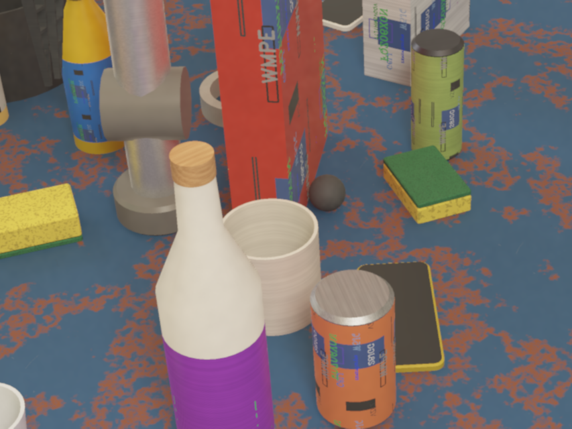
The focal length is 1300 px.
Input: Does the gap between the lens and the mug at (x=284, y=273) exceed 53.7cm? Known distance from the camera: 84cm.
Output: Yes
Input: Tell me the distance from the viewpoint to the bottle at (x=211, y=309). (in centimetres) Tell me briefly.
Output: Seen from the camera, the bottle at (x=211, y=309) lies at a depth of 67.4cm.
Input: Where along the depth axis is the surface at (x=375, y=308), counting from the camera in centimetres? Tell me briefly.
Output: The z-distance from the camera to the surface at (x=375, y=308) is 74.8cm.
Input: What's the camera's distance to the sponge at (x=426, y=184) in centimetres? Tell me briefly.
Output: The sponge at (x=426, y=184) has a depth from the camera of 96.5cm.
